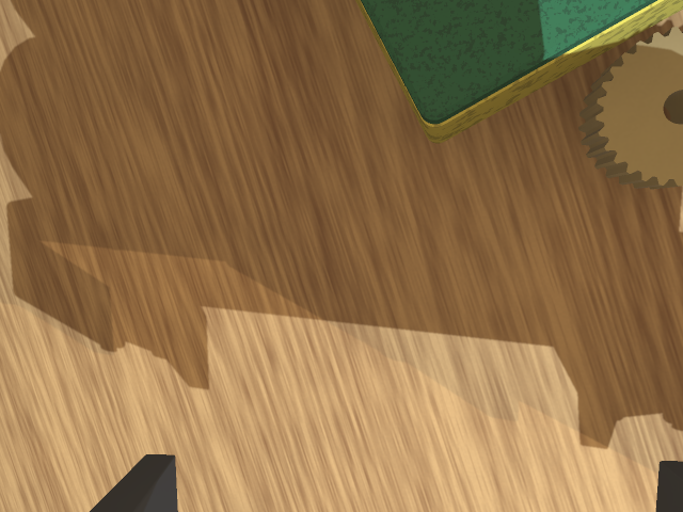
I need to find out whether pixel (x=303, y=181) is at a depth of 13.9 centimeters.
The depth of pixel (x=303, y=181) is 12.1 centimeters.
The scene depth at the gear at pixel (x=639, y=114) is 9.1 centimeters.
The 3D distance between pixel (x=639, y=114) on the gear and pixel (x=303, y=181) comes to 7.5 centimeters.
